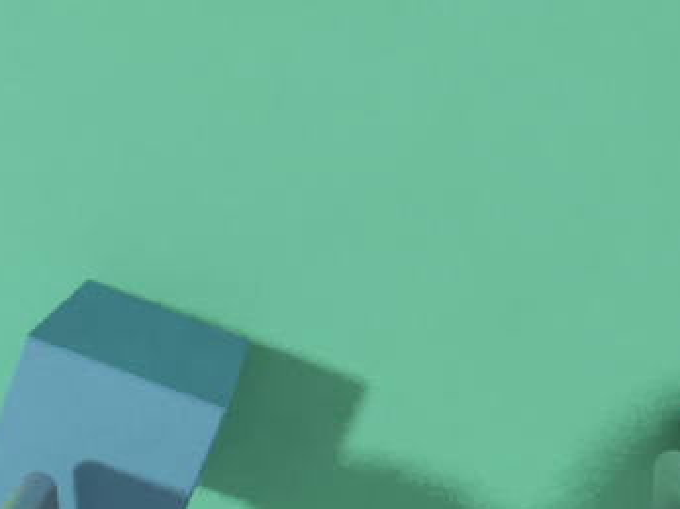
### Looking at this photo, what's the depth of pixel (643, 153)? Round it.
Approx. 6 in.

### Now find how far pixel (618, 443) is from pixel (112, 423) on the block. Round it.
Approx. 4 in.

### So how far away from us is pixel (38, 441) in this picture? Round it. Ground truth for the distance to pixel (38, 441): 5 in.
5 in.

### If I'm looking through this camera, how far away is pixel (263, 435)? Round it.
Approx. 6 in.

